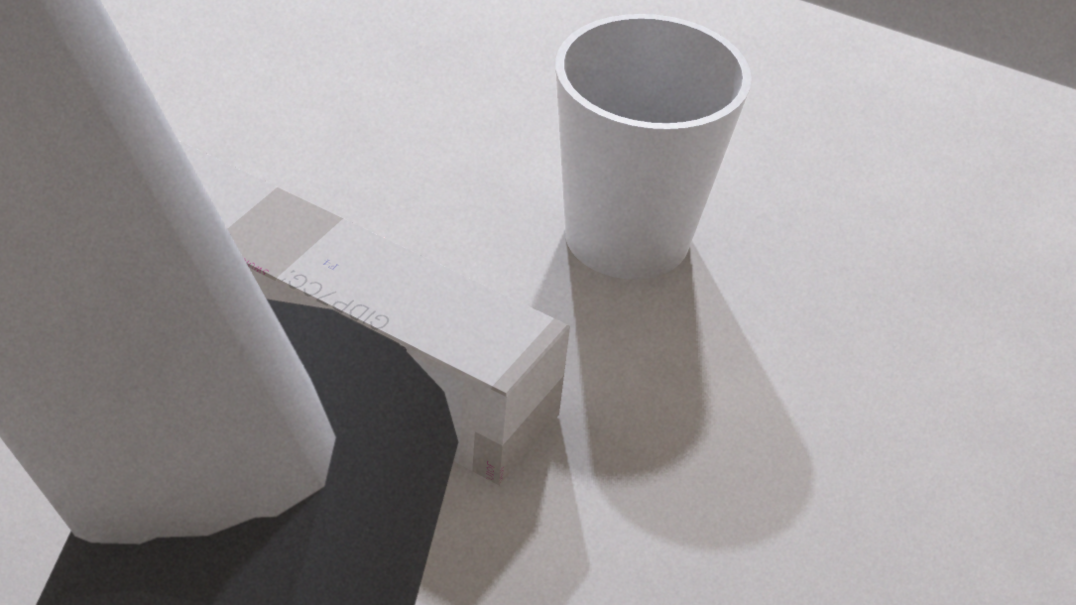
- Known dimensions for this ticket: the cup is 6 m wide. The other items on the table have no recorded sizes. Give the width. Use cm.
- Roughly 6 cm. The 6 m figure must have the wrong number or unit.
